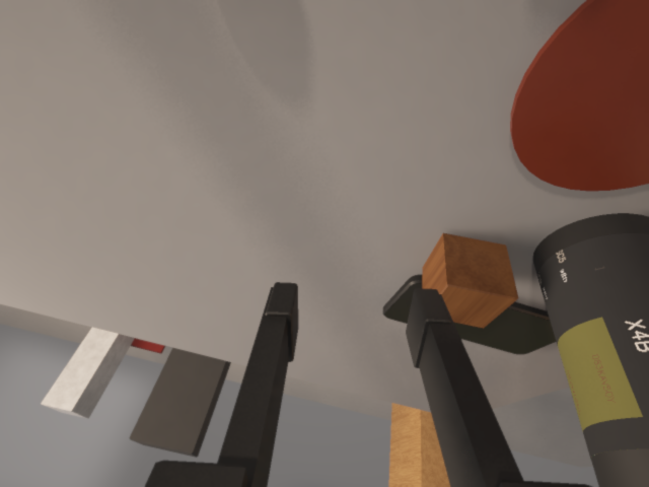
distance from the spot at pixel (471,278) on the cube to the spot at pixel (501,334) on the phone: 14 centimeters
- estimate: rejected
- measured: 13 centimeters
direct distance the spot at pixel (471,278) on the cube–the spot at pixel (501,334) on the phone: 13 centimeters
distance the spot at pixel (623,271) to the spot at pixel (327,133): 16 centimeters
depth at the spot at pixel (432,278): 21 centimeters
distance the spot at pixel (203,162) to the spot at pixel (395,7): 13 centimeters
